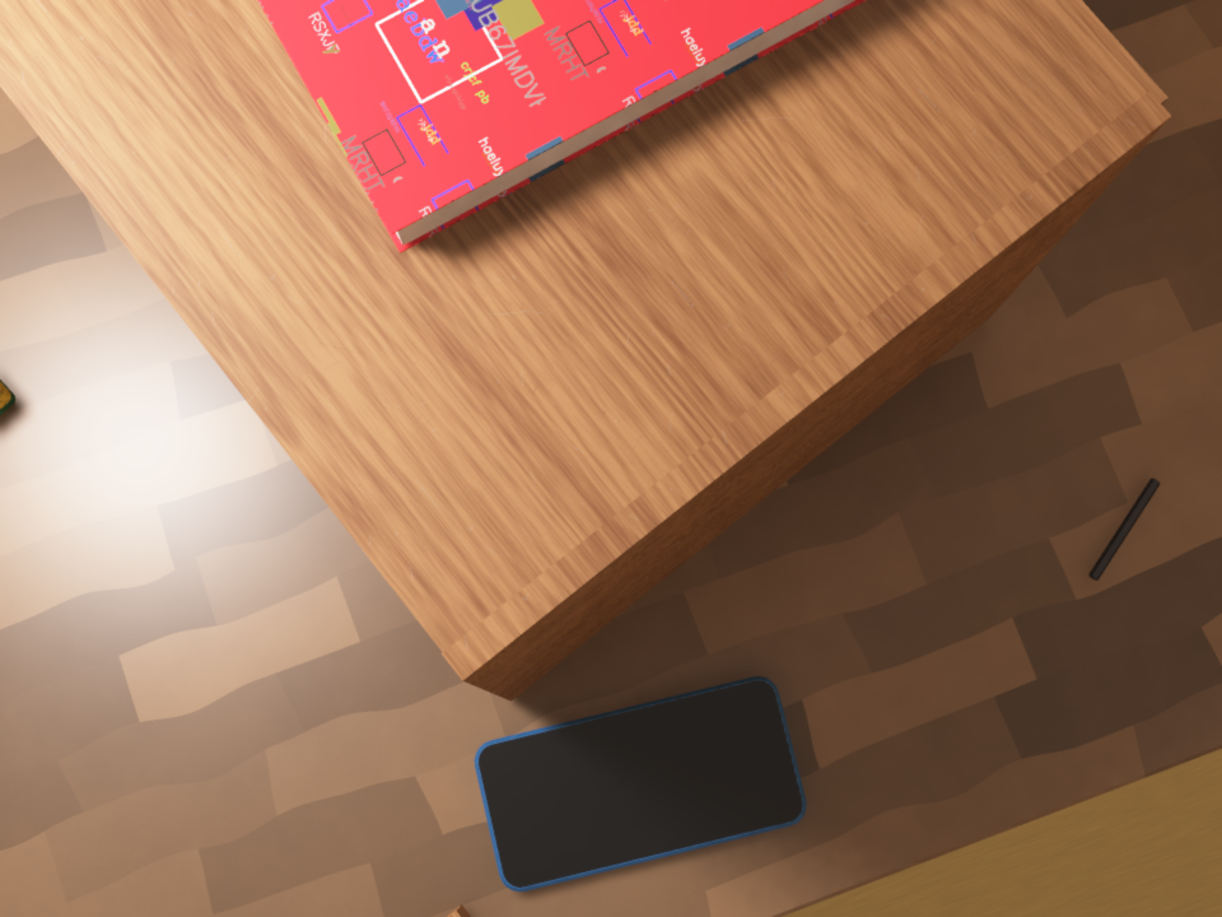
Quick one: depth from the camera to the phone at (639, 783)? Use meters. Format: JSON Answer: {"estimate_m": 0.835}
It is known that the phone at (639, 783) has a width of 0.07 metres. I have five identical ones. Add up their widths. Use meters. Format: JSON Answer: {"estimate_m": 0.35}
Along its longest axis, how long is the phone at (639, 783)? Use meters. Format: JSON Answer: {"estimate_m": 0.144}
